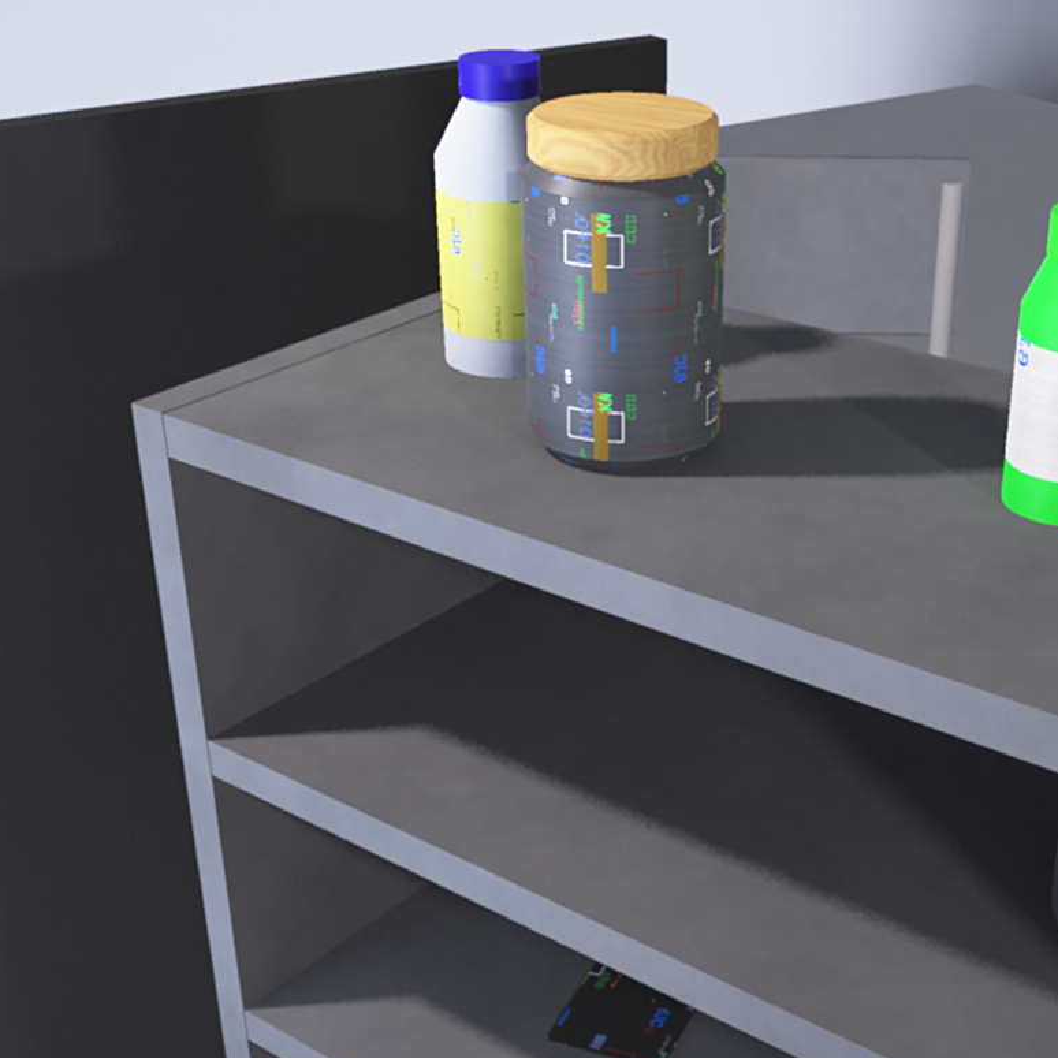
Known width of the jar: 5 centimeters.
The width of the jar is 5 centimeters.
